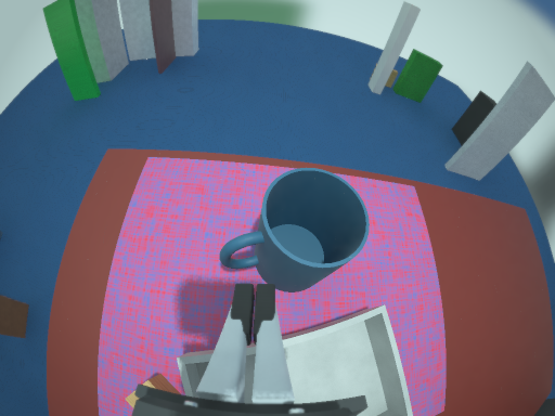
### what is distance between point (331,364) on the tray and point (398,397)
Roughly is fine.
around 9 centimeters

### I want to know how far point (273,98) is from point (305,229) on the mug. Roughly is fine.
around 179 centimeters

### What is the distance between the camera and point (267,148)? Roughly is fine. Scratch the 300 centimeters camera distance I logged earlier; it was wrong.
around 146 centimeters

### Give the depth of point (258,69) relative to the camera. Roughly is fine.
around 204 centimeters

